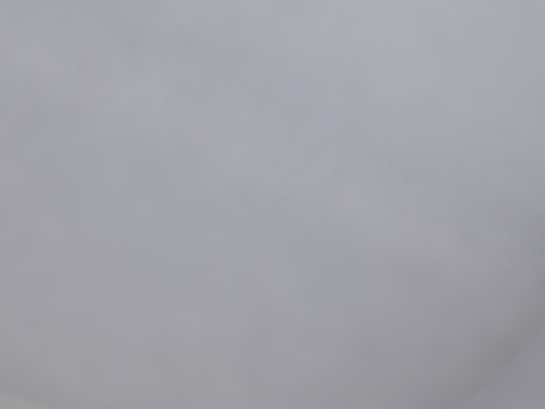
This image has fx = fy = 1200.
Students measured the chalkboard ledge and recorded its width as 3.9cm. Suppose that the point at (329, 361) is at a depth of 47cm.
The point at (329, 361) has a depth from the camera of 47cm.
